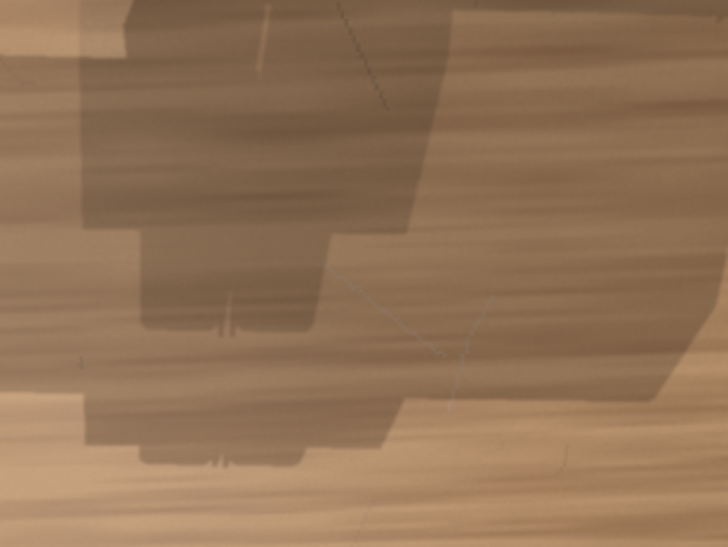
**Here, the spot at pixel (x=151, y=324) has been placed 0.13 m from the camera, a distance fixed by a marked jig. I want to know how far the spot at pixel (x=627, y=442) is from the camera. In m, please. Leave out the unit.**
0.151

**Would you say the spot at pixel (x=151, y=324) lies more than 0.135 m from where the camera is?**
No.

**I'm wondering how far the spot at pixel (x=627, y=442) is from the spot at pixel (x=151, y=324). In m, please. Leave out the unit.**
0.079

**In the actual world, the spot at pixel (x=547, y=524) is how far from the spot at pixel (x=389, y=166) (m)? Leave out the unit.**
0.067

